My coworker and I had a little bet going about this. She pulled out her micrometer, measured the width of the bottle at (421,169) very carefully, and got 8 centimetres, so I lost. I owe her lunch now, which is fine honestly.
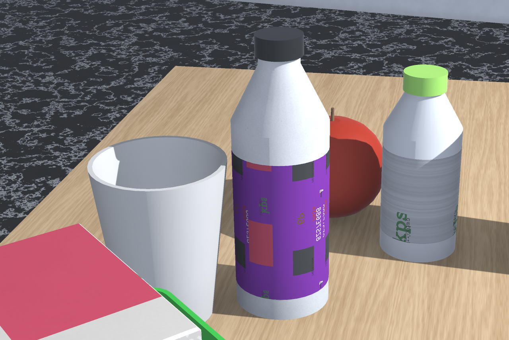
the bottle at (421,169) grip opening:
8 centimetres
